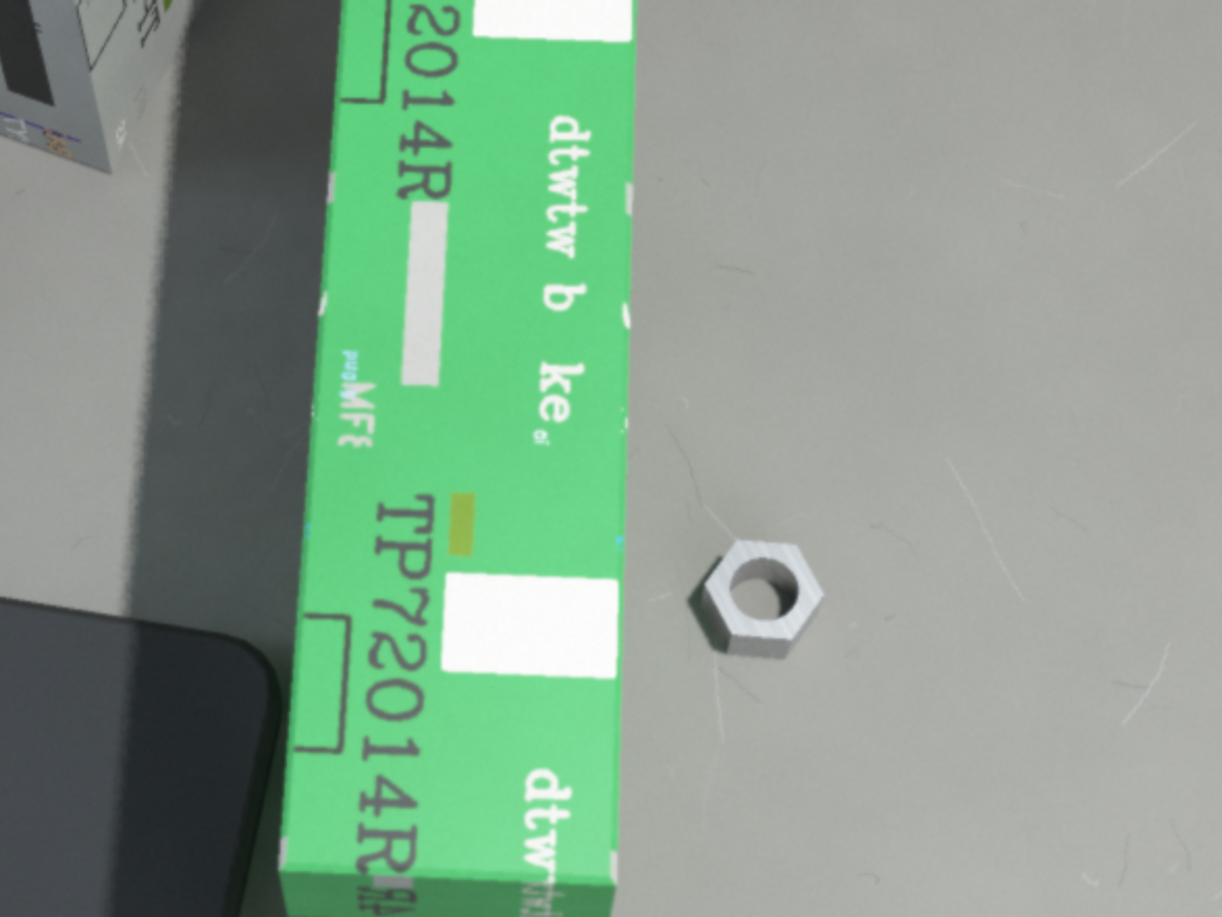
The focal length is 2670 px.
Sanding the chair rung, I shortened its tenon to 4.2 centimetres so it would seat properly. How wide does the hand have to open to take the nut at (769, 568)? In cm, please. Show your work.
Distance from the camera ≈ 41.5 cm
Opposite edges: (704, 594), (820, 604)
Apparent span = √((820 - 704)² + (604 - 594)²) = 116 px
Actual span = distance from the camera × apparent span / focal length = 41.5 × 116 / 2670 = 1.8 cm
